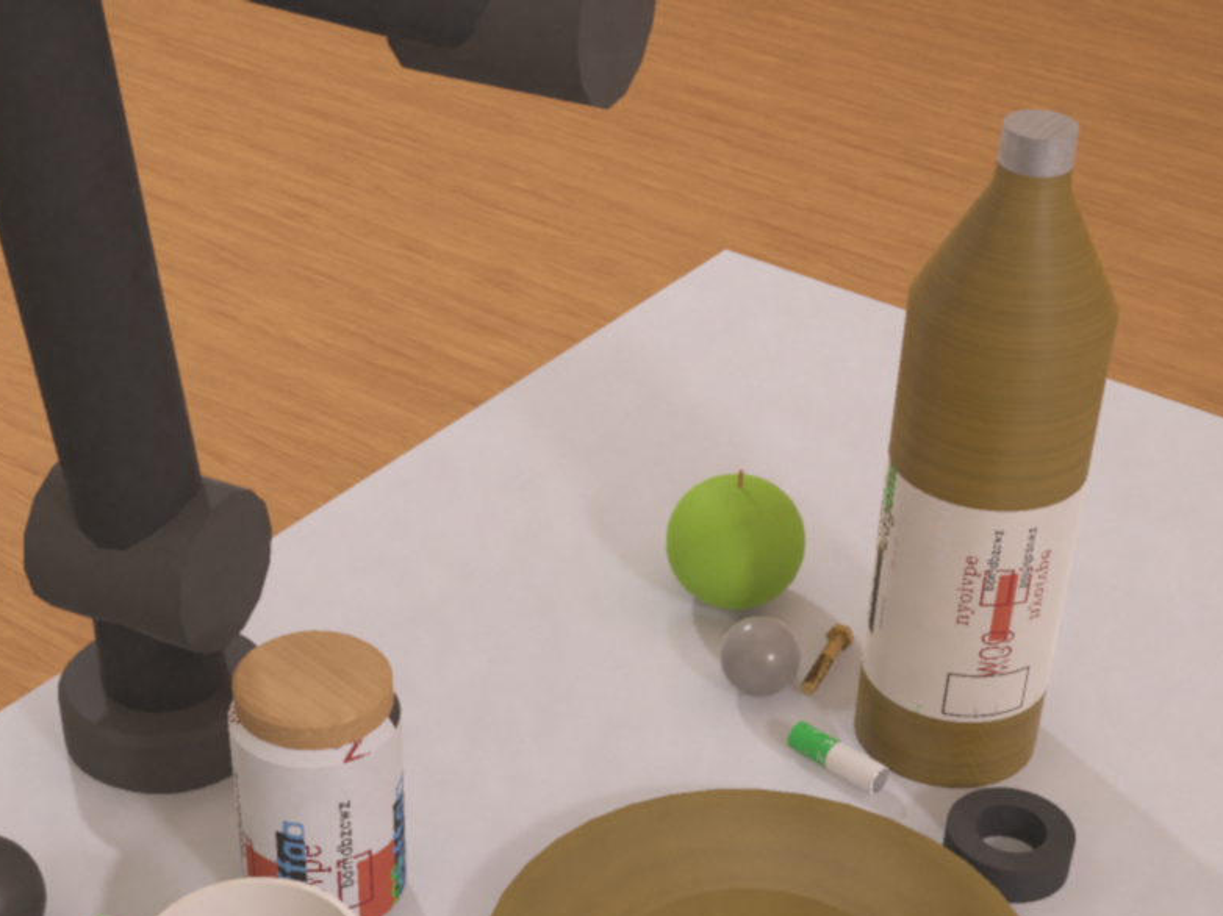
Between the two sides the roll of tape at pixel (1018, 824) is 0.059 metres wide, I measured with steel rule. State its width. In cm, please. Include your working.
Real size = 5.9 cm (your figure)
There's nothing to calculate: the width is 5.9 cm.
